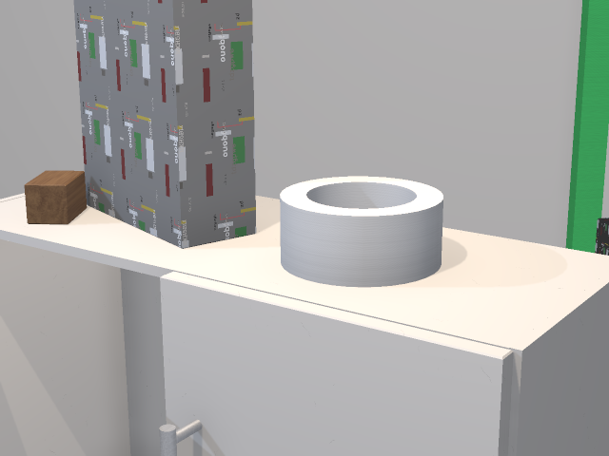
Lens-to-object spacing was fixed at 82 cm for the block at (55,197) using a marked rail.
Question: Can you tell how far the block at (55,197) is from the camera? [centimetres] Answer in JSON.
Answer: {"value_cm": 82}

